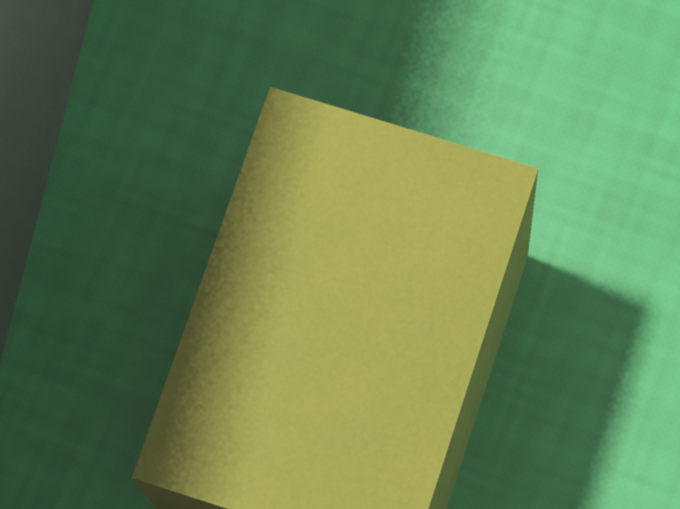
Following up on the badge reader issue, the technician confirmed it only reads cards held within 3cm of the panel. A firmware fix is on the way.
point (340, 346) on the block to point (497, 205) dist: 3.2cm
